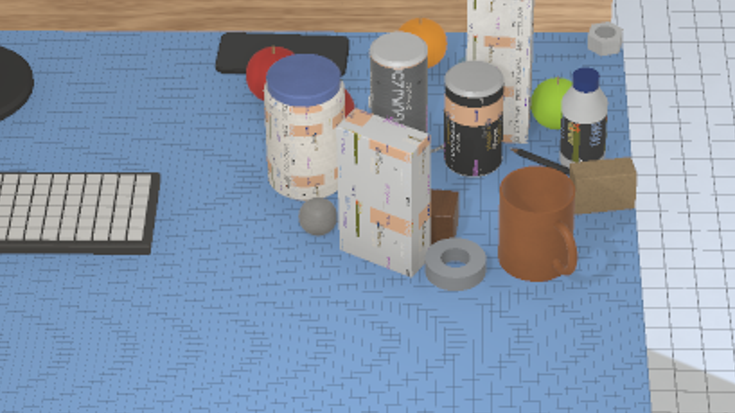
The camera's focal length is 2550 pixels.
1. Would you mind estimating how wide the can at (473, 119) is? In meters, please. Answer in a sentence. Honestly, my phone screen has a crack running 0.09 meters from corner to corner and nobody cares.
I'd say 0.06 meters.
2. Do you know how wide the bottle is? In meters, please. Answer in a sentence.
My estimate is 0.05 meters.
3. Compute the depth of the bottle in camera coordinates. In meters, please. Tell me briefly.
Estimated at 2.84 meters.
